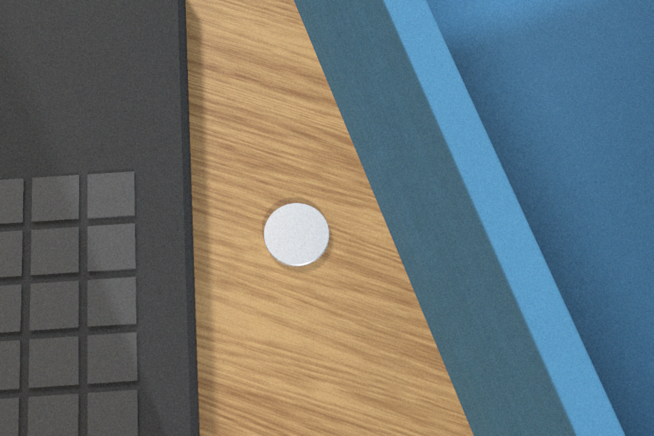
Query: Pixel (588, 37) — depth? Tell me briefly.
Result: Roughly 41.3cm.
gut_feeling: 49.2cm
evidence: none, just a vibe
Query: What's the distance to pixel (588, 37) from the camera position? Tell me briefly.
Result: About 41.3cm.
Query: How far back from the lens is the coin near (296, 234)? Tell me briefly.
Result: About 38.7cm from the camera.
